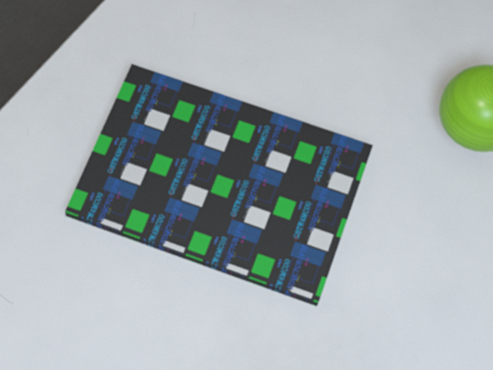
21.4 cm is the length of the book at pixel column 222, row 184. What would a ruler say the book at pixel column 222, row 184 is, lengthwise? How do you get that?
True span = 21.4 cm (from the question)
There's nothing to calculate: the length is 21.4 cm.
